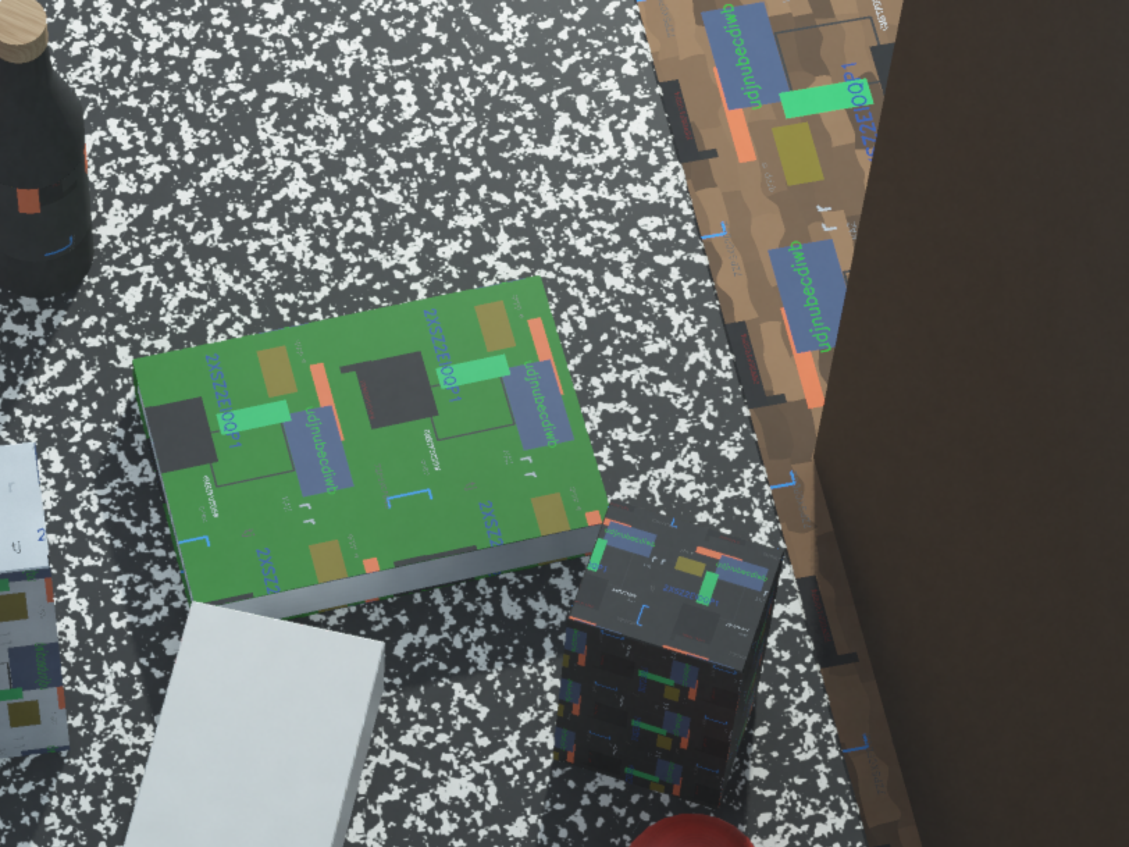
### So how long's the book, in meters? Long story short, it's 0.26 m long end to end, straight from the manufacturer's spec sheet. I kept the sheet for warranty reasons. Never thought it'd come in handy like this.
0.26

